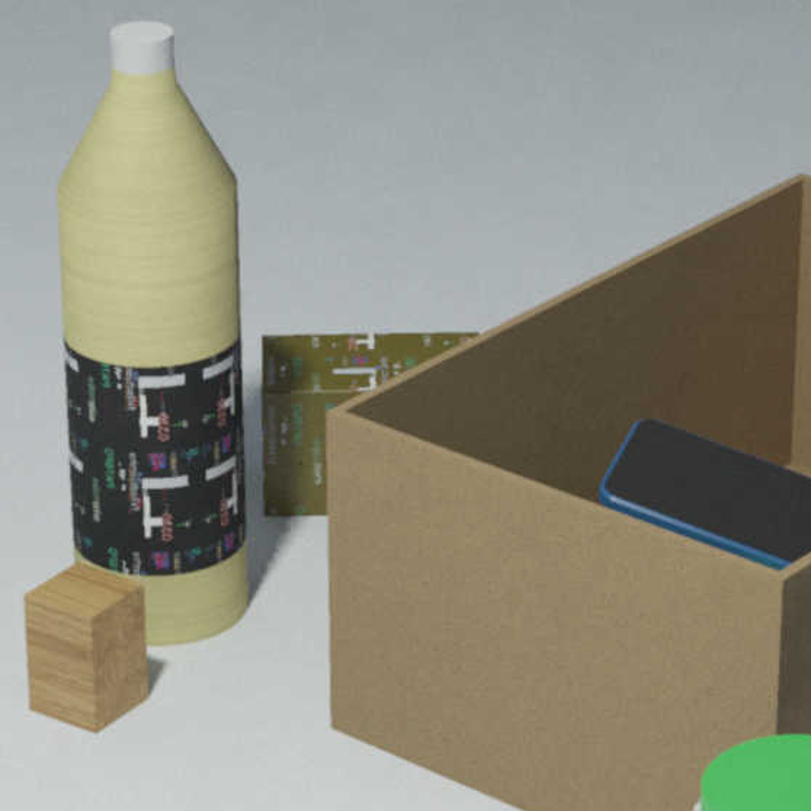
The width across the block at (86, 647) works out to 0.06 meters.
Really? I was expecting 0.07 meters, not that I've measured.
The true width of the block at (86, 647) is 0.06 meters.
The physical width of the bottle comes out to 0.09 meters.
